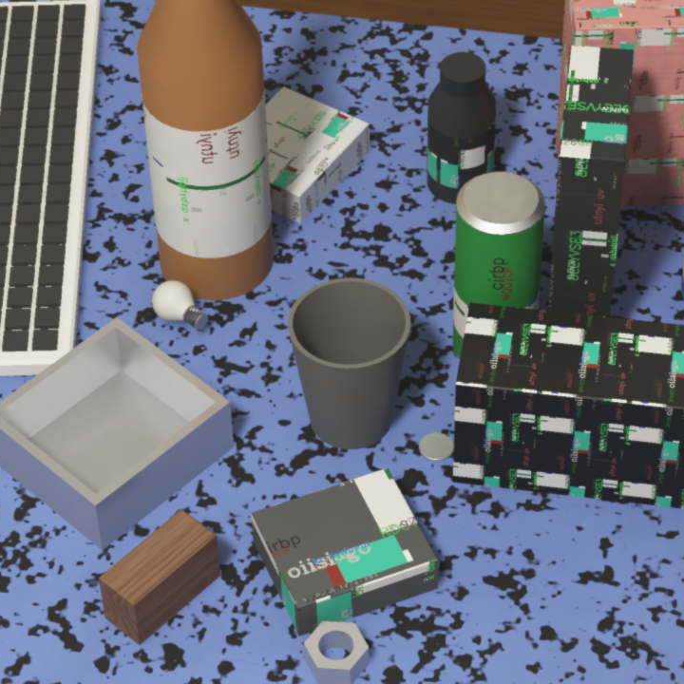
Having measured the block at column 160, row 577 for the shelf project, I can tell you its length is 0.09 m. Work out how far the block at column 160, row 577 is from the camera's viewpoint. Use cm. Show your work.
Real span = 9.0 cm (your figure)
Endpoints: (108, 620), (211, 532)
Span in the image = √((211 − 108)² + (620 − 532)²) = 135 px
Focal length ≈ 2360 px
Distance from the camera = focal length × real span / span in the image = 2360 × 9.0 / 135 = 157.3 cm
